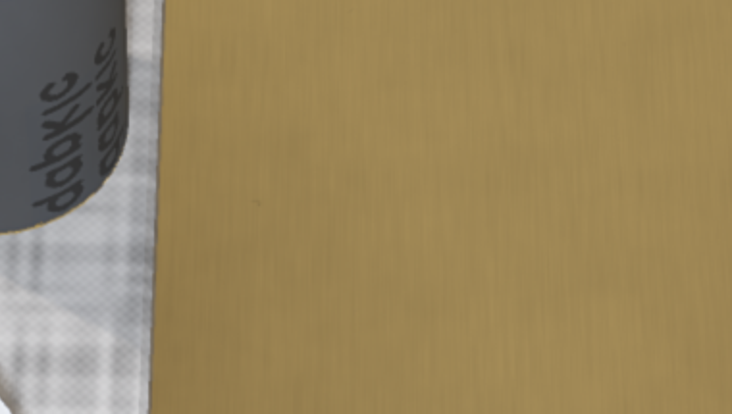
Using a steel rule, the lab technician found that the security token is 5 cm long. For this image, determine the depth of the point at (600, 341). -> The depth is 187 cm.
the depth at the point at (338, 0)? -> Maybe 198.2 cm.
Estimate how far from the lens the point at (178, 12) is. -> 197.5 cm, roughly.
